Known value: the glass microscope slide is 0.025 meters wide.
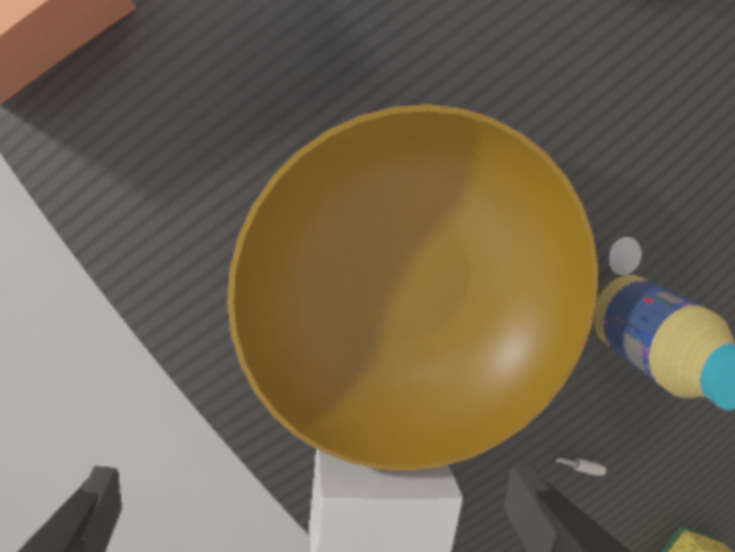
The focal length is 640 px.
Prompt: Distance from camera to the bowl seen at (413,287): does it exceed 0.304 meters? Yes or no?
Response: yes

